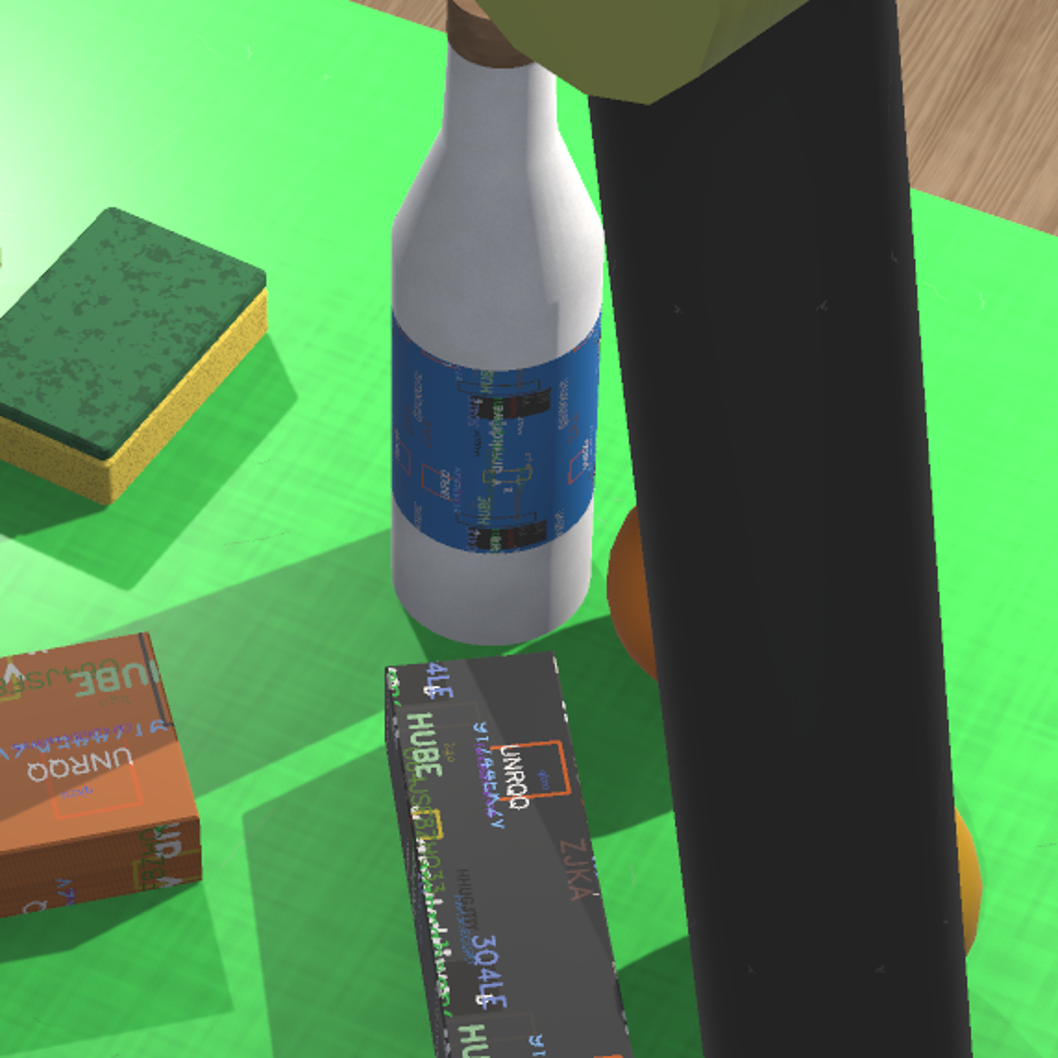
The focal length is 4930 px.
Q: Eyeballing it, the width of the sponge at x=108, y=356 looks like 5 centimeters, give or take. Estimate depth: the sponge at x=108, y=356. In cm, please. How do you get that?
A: True size ≈ 6.6 cm
Opposite edges: (31, 285), (184, 422)
Size in pixels = √((184 − 31)² + (422 − 285)²) = 205 px
Distance from the camera = focal length × true size ÷ size in pixels = 4930 × 6.6 ÷ 205 = 158.7 cm
